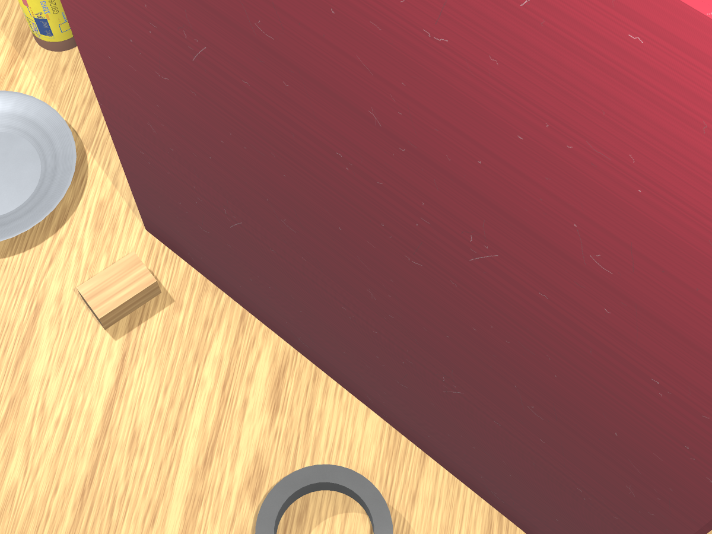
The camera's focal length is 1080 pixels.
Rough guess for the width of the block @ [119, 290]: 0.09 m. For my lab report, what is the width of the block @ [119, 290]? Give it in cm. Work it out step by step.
Distance from the camera ≈ 90.7 cm
Opposite edges: (90, 309), (148, 270)
Size in pixels = √((148 - 90)² + (309 - 270)²) = 70 px
True size = distance from the camera · size in pixels / focal length = 90.7 · 70 / 1080 = 5.9 cm
